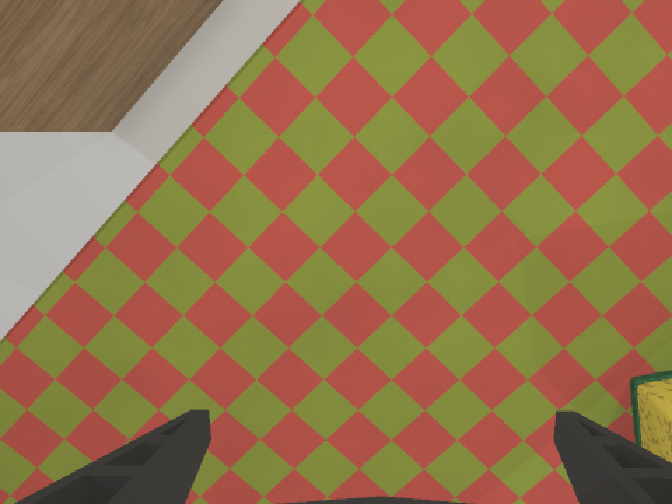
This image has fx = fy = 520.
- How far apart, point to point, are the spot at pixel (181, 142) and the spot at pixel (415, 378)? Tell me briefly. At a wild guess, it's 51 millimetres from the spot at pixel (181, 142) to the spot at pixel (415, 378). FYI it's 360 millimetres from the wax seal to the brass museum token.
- roughly 143 millimetres
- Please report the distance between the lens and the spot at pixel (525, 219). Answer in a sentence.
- I'd estimate 212 millimetres.
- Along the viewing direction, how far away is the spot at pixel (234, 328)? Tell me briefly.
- Roughly 235 millimetres.
